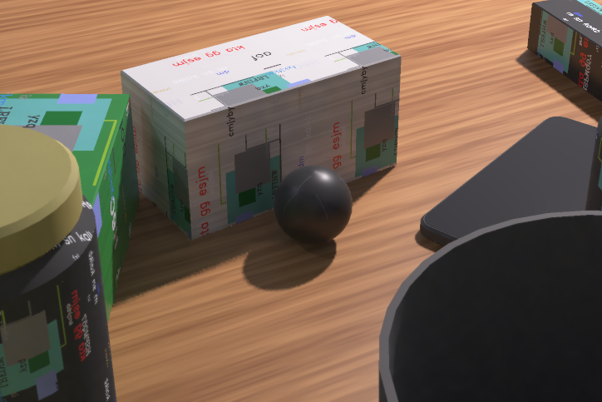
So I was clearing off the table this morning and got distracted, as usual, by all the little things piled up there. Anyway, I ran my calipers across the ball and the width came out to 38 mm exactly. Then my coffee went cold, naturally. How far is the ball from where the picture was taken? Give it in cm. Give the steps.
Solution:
Physical size ≈ 3.8 cm (your figure)
Endpoints: (284, 232), (340, 176)
Apparent size = √((340 − 284)² + (232 − 176)²) = 79 px
Focal length ≈ 1070 px
Distance from the camera = focal length × physical size / apparent size = 1070 × 3.8 / 79 = 51.5 cm
